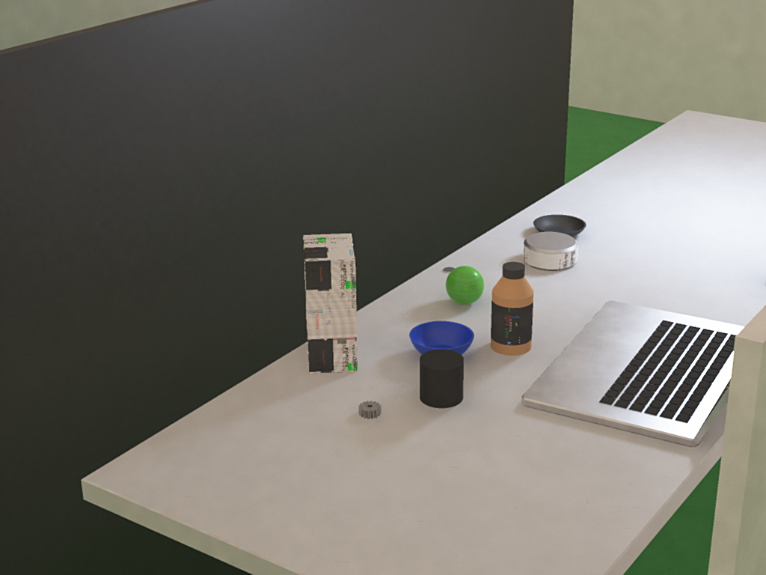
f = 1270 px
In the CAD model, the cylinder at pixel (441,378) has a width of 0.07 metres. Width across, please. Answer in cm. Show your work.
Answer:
Physical size = 7.0 cm (as stated)
Answer: 7.0 cm
